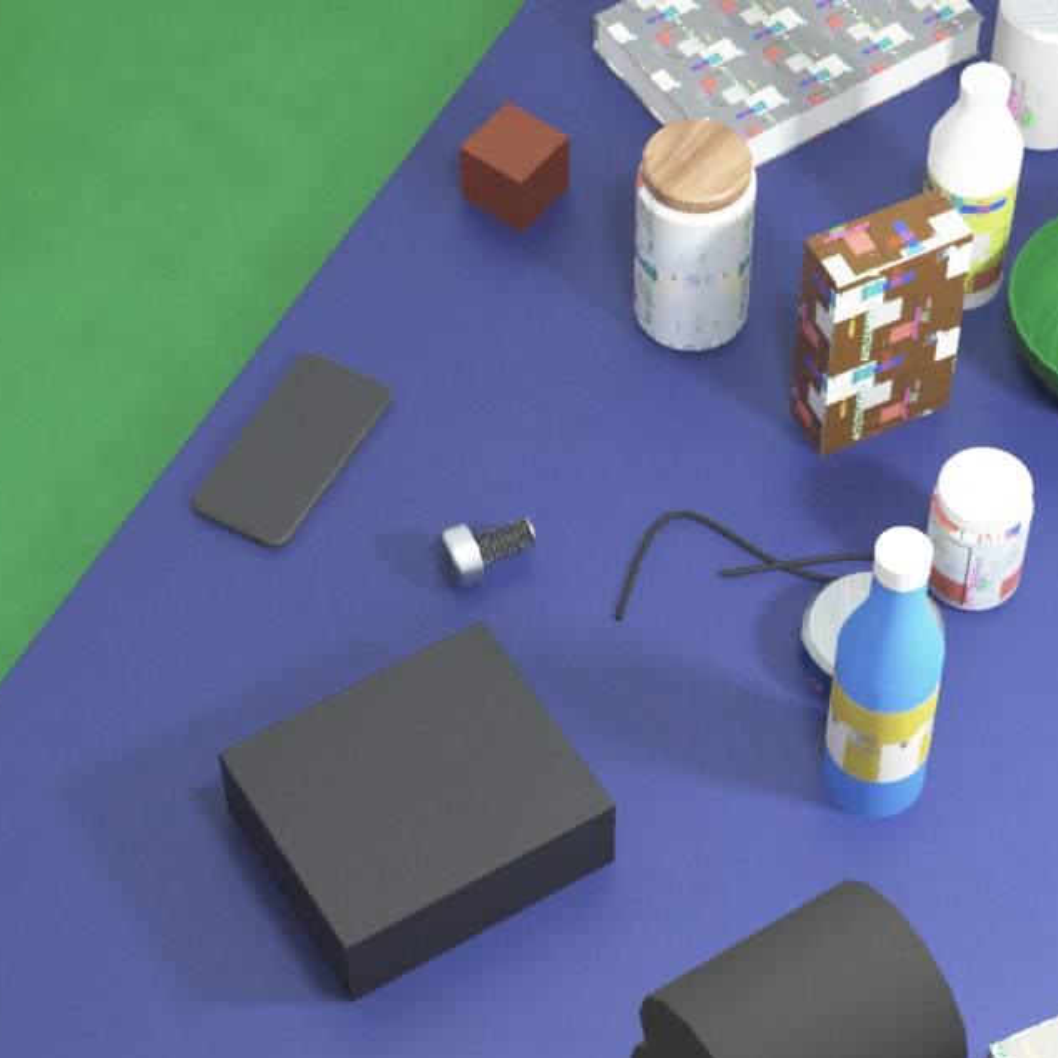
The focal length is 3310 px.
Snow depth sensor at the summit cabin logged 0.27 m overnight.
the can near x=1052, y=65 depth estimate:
2.16 m
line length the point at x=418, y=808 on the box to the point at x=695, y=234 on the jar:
0.41 m
